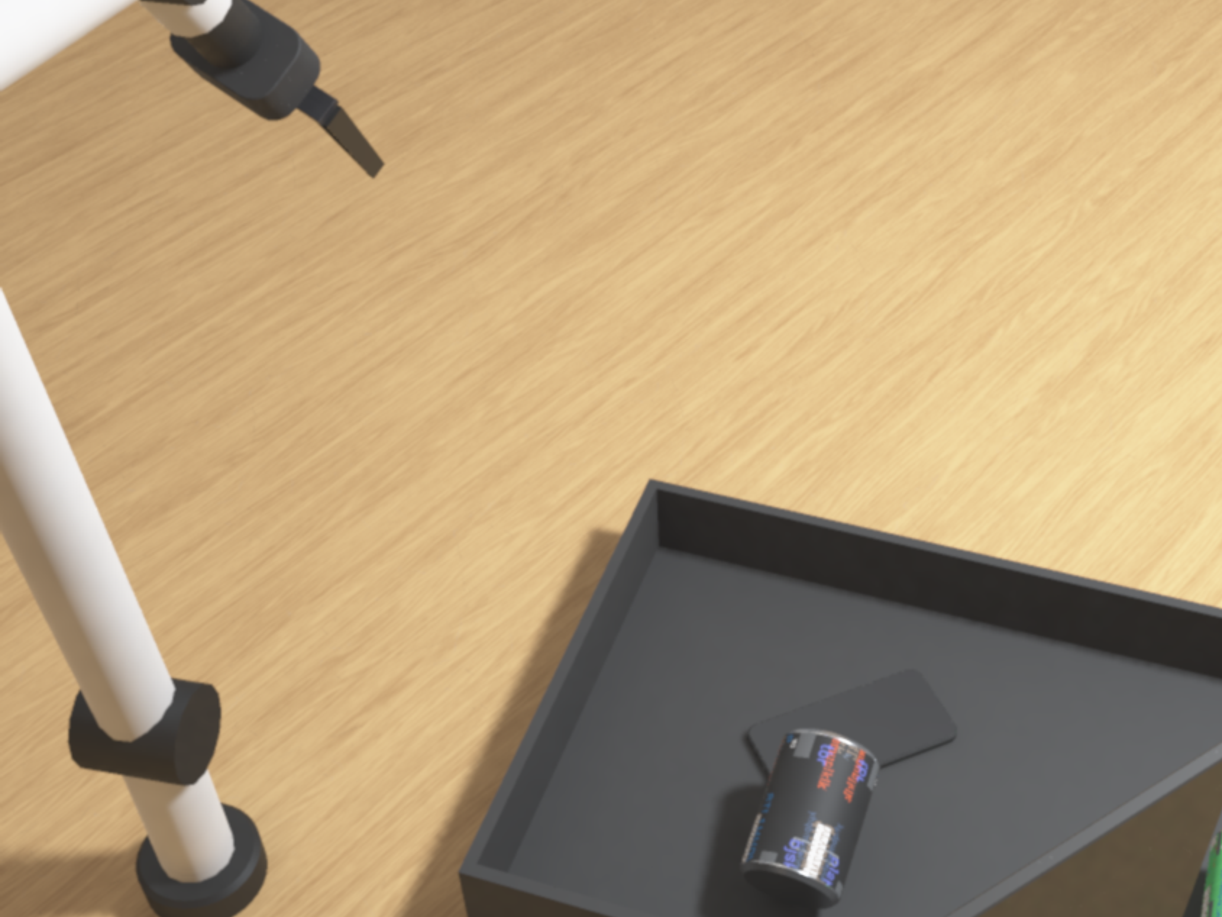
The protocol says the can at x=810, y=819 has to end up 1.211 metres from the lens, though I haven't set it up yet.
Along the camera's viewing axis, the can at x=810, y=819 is 1.181 metres out.
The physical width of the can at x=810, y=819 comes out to 0.072 metres.
